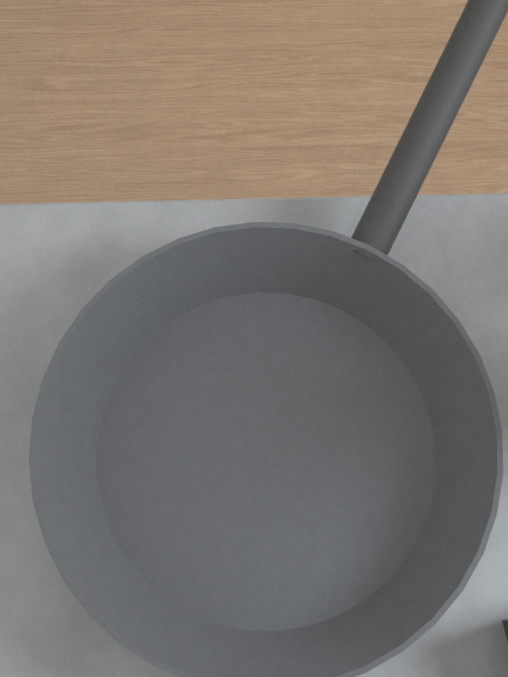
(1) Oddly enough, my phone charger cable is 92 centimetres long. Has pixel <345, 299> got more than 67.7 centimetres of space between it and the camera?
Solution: No
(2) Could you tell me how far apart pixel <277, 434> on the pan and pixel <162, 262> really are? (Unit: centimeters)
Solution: Roughly 11.2 centimetres.
